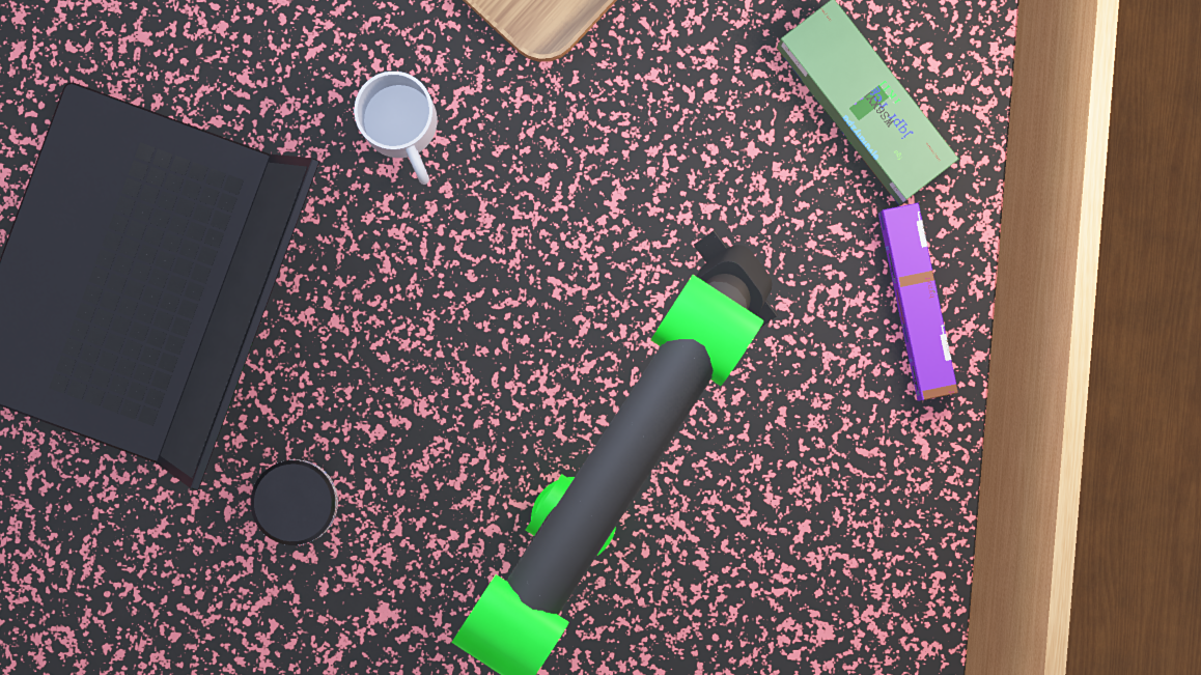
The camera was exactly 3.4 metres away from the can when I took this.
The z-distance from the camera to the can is 3.4 metres.
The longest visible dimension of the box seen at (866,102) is 0.23 metres.
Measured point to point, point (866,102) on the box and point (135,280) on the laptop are 0.86 metres apart.
